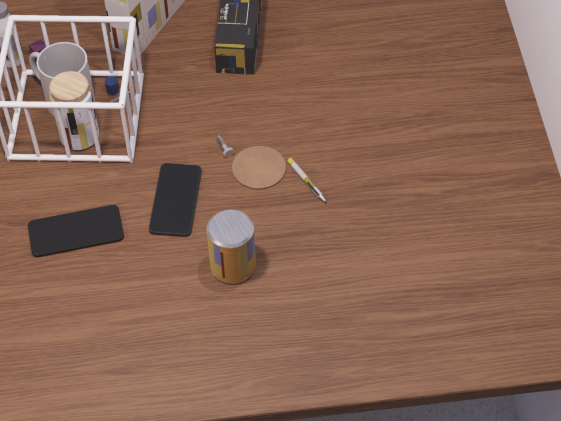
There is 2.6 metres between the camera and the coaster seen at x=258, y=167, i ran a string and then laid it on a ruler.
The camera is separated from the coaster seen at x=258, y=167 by 2.6 metres.
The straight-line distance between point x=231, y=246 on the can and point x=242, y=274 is 0.1 metres.
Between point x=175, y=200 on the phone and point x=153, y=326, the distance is 0.29 metres.
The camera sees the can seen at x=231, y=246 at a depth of 2.33 metres.
